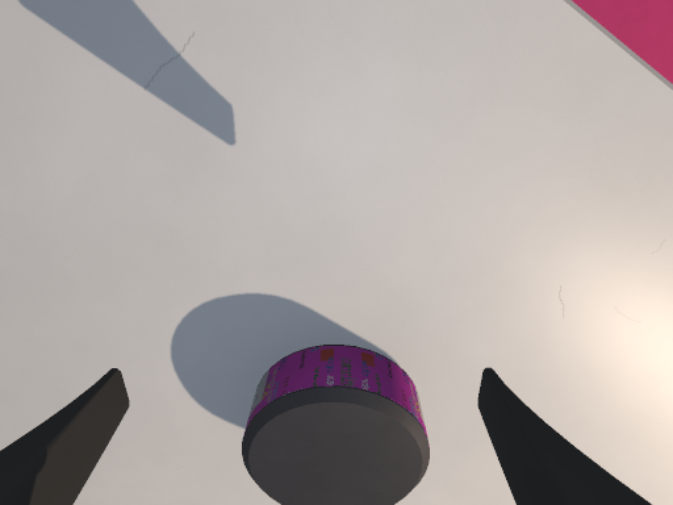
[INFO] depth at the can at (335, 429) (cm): 16.4
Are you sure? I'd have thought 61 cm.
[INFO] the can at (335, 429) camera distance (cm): 16.4
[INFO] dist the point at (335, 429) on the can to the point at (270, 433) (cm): 2.8
